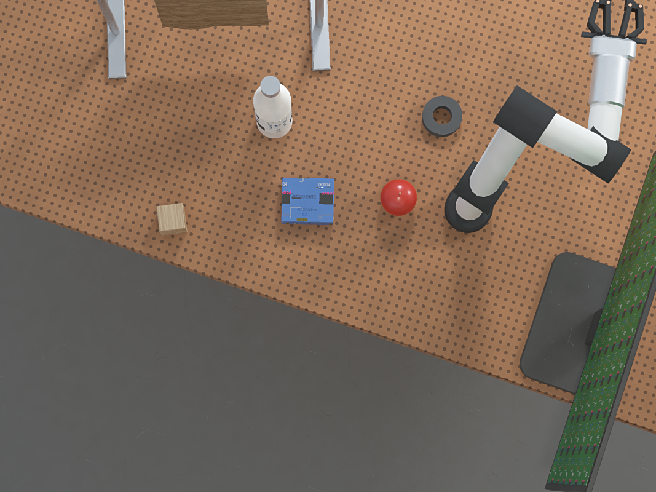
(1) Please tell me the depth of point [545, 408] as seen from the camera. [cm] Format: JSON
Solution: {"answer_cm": 315}
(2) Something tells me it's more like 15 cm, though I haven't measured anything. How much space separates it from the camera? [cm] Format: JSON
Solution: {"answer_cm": 315}
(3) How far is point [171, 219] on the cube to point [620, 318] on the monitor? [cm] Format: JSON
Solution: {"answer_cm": 75}
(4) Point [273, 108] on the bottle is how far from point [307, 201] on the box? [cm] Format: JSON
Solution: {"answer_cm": 19}
